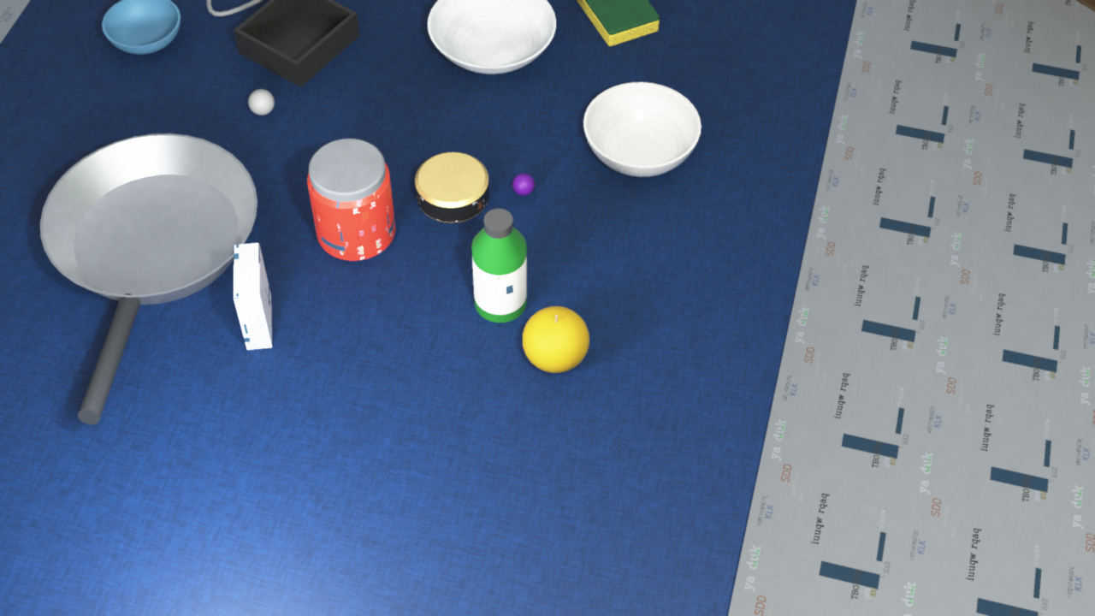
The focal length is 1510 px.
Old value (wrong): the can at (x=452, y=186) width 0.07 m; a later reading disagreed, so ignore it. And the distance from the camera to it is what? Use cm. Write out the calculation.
Actual size ~ 8.3 cm
Endpoints: (416, 187), (488, 187)
Apparent size = 488 - 416 = 72 px
Distance from the camera = focal length * actual size / apparent size = 1510 * 8.3 / 72 = 174.1 cm
